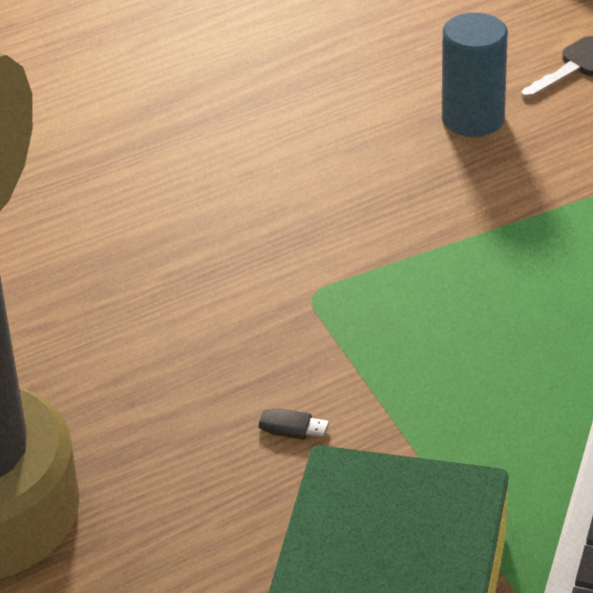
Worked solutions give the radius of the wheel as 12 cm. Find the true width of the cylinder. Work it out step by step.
Depth ≈ 88.6 cm
Endpoints: (443, 74), (506, 74)
Size in the image = 506 - 443 = 63 px
Focal length ≈ 2050 px
Physical size = depth · size in the image / focal length = 88.6 · 63 / 2050 = 2.7 cm
